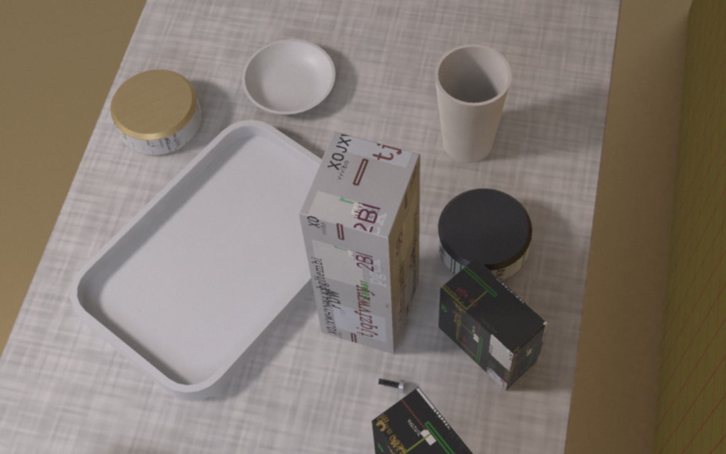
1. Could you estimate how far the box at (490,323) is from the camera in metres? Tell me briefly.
Roughly 0.845m from the viewpoint.
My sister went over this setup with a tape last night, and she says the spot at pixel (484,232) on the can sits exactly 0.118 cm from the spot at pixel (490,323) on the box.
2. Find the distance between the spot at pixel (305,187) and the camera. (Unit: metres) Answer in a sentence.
That's 1.006m.
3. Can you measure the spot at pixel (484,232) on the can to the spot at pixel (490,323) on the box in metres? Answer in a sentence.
I think there's been a mix-up: it looks like 0.118m, not 0.118 cm.
